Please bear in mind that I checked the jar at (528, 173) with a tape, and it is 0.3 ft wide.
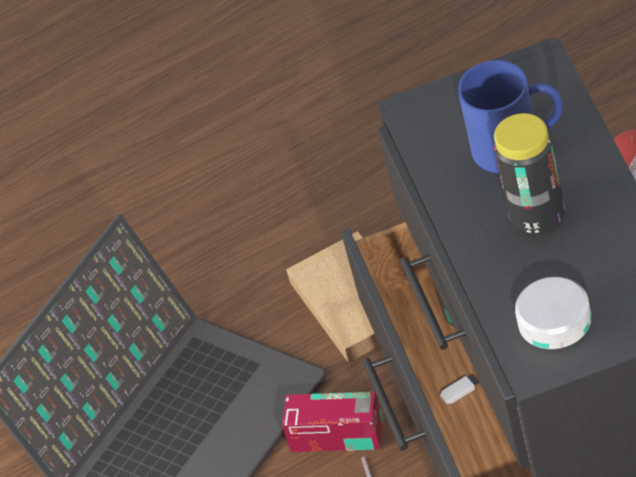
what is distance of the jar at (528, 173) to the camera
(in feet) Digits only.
17.7

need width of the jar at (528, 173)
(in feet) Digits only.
0.3

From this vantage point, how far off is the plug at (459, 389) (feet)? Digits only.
19.3

